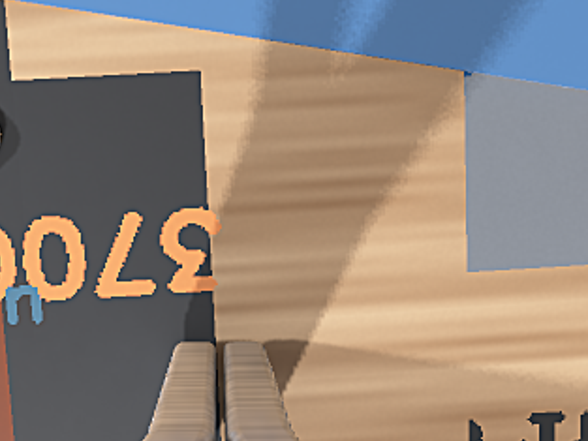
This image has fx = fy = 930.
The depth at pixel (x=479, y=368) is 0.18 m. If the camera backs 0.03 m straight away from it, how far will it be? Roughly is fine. 0.21 m
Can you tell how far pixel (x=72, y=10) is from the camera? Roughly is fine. roughly 0.17 m
